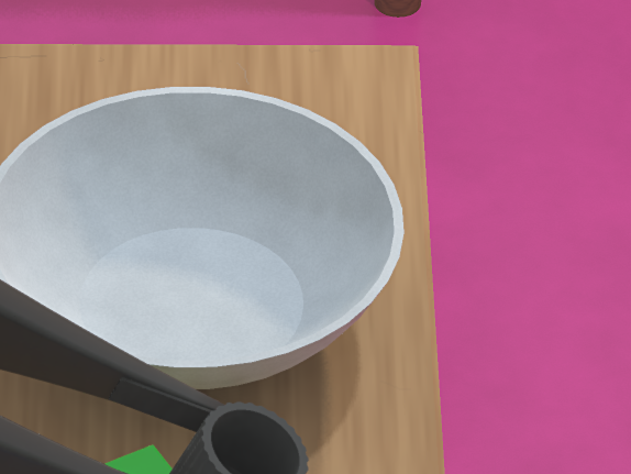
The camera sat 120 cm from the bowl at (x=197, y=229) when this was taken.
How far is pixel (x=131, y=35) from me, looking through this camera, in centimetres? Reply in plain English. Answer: The depth is 218.7 cm.
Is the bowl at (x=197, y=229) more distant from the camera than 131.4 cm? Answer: no
